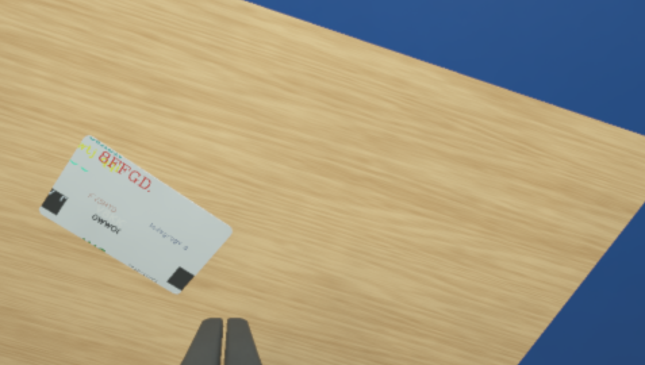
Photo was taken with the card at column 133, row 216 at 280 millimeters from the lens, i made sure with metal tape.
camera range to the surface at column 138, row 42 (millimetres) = 240
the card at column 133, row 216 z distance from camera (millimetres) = 280
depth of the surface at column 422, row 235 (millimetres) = 299
